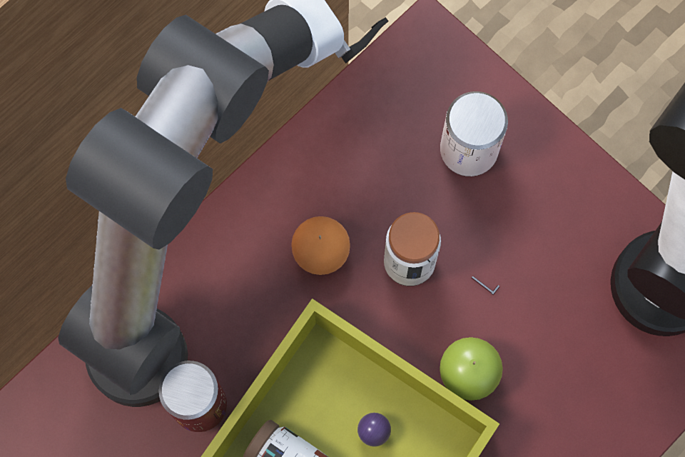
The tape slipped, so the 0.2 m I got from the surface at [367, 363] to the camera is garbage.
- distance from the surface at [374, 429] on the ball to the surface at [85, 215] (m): 0.6
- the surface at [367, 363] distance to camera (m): 1.6
